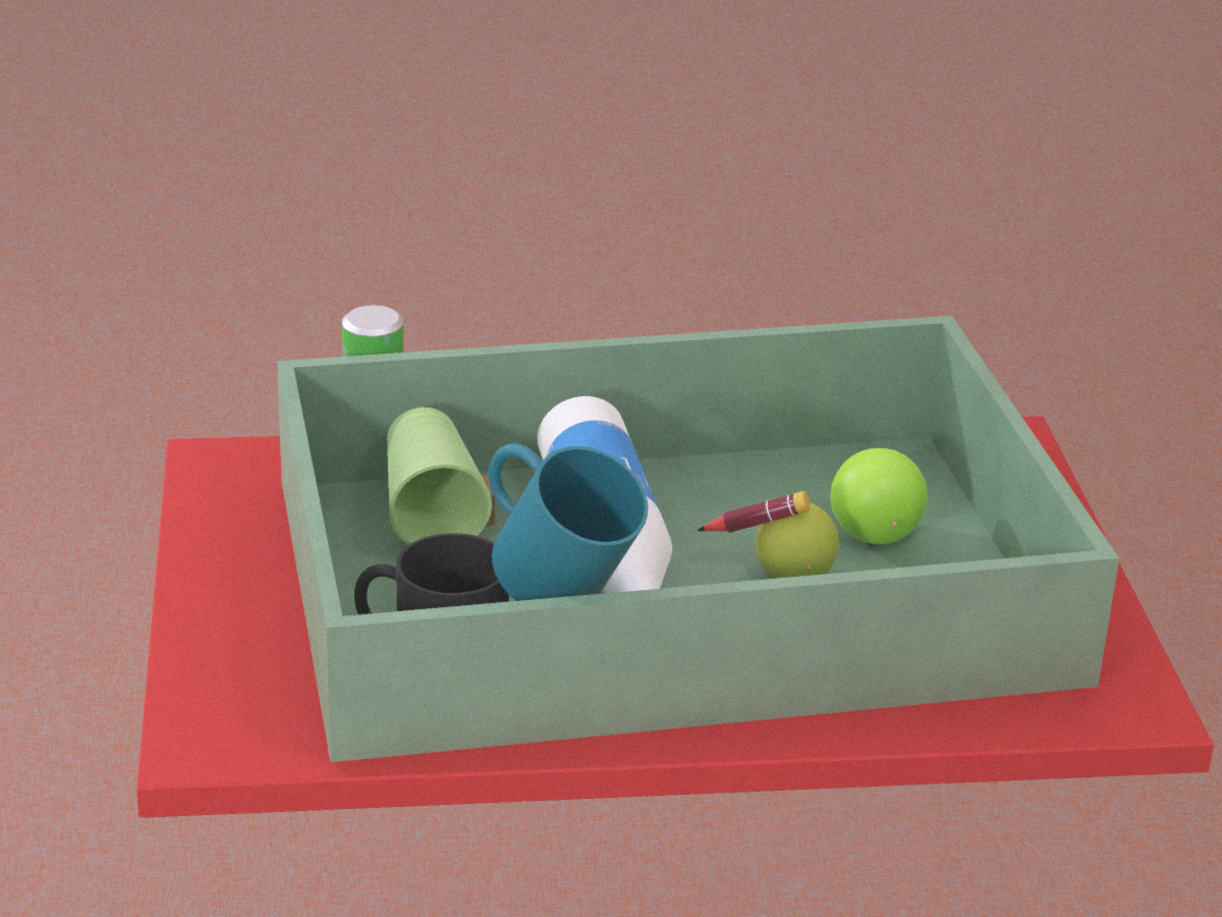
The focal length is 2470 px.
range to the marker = 2 m
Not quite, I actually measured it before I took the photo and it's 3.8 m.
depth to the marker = 3.8 m
